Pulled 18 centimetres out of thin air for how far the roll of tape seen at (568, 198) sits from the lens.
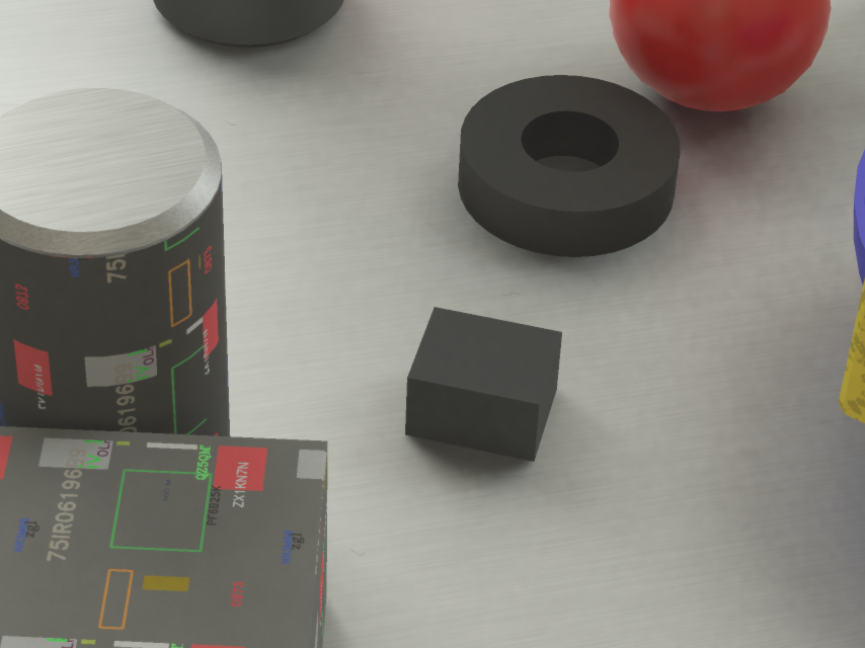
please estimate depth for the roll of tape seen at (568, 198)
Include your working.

Actual size ≈ 7.0 cm
Edges: (460, 156), (676, 175)
Size in pixels = √((676 - 460)² + (175 - 156)²) = 217 px
Focal length ≈ 2400 px
Distance from the camera = focal length · actual size / size in pixels = 2400 · 7.0 / 217 = 77.4 cm
